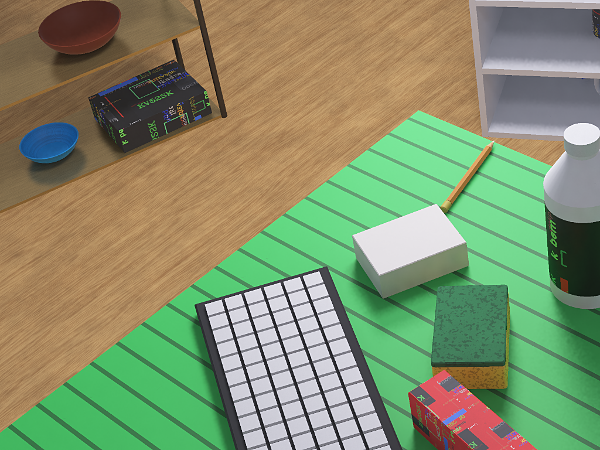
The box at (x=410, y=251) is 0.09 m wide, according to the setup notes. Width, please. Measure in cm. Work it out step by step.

Physical size = 9.0 cm (given)
No estimate is needed, so the answer is 9.0 cm.
